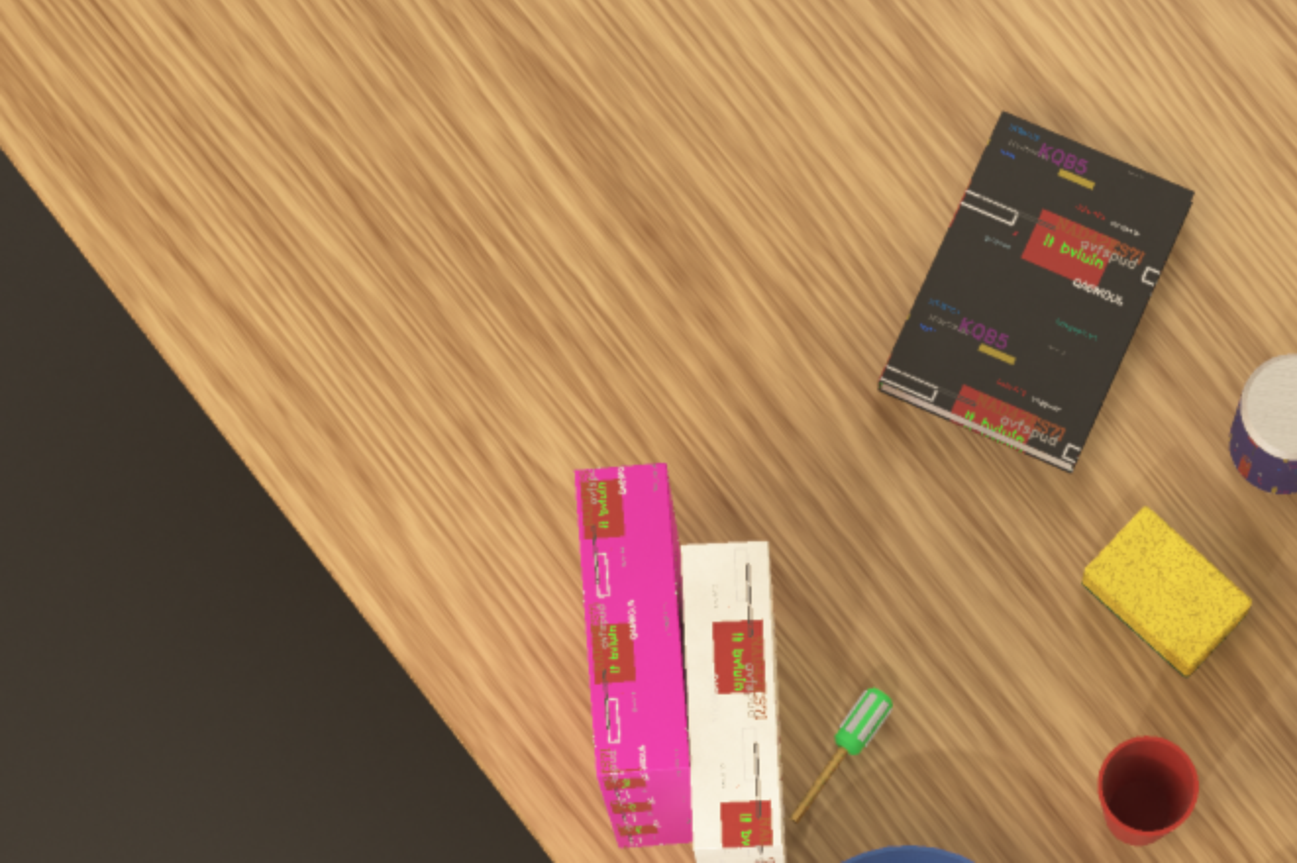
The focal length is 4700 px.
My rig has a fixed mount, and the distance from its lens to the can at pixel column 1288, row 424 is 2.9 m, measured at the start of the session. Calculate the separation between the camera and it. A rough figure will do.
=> 2.9 m
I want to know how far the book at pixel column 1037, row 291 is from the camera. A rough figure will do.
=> Approx. 3 m
